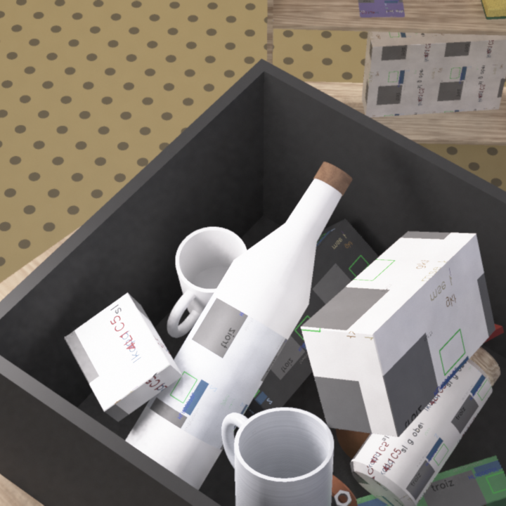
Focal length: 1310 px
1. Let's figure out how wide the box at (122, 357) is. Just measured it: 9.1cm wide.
9.1cm
